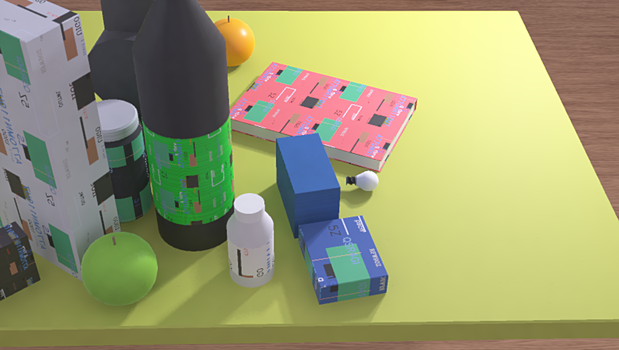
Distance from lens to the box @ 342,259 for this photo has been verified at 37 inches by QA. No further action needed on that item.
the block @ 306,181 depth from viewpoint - 39 inches
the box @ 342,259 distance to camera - 37 inches
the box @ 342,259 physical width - 3 inches
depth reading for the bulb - 42 inches
